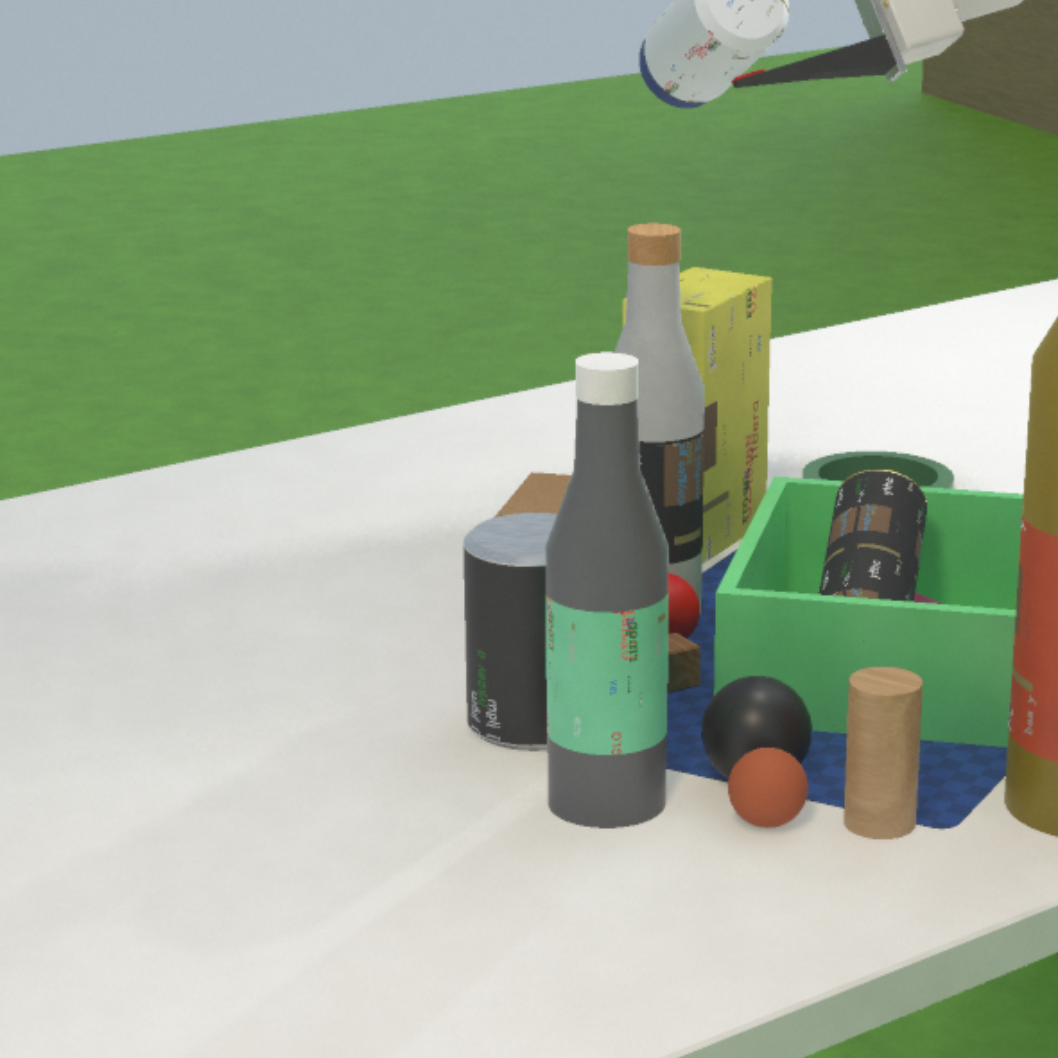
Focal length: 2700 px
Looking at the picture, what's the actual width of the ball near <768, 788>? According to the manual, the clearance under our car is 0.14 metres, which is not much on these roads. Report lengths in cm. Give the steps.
Distance ~ 132.3 cm
Edge pixels: (728, 788), (807, 788)
Size in pixels = 807 - 728 = 79 px
True size = distance * size in pixels / focal length = 132.3 * 79 / 2700 = 3.9 cm
